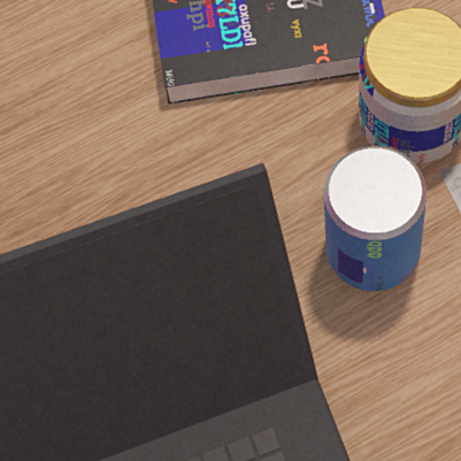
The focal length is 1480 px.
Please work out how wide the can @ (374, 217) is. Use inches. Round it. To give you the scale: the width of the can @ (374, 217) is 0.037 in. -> About 3 in, going by the photo. Is 0.037 in a typo?
